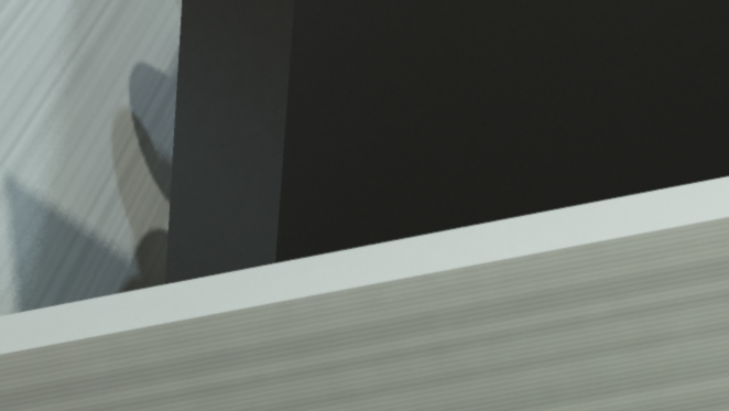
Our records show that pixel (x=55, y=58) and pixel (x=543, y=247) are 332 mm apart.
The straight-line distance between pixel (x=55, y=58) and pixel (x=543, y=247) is 332 mm.
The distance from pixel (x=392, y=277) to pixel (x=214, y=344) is 29 mm.
